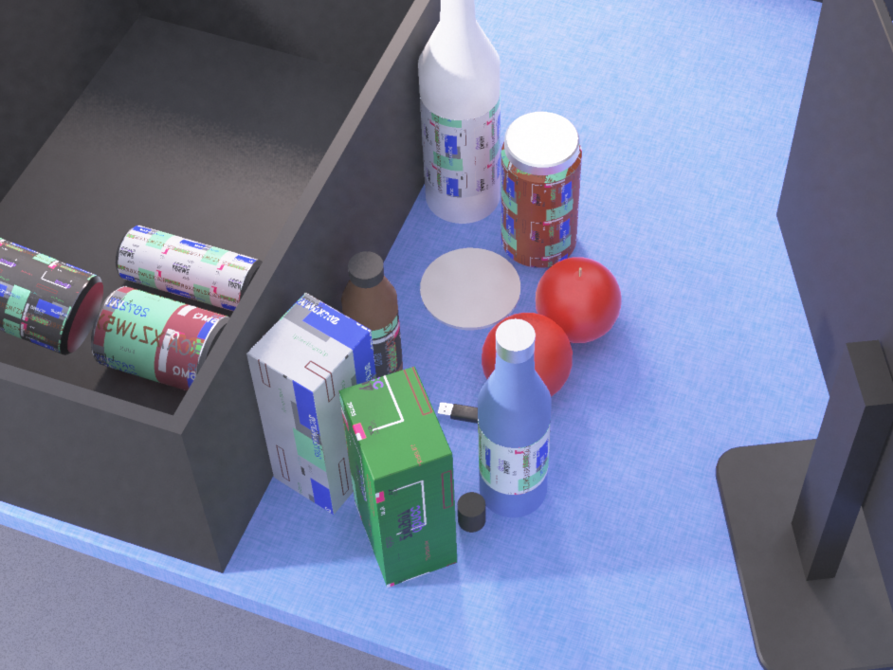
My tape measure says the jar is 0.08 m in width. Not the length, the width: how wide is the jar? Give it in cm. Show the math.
Actual size ≈ 8.0 cm (from the question)
So the width is 8.0 cm.
